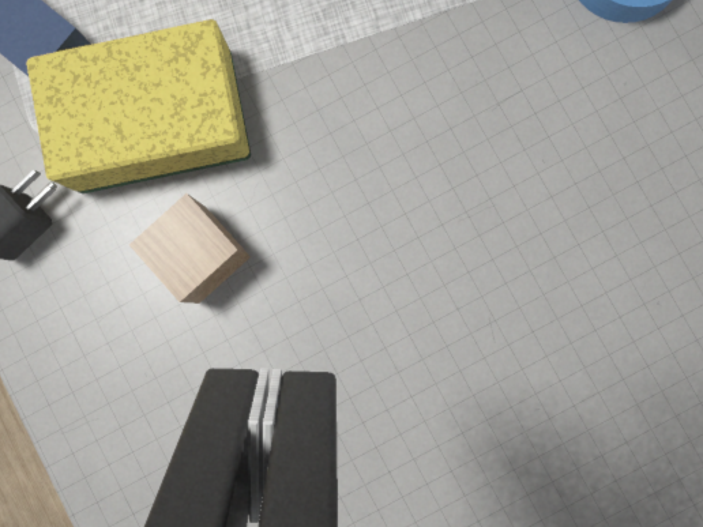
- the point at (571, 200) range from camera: 37 centimetres
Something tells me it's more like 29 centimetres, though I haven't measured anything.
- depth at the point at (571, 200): 37 centimetres
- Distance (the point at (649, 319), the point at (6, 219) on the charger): 36 centimetres
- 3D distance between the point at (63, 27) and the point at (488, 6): 25 centimetres
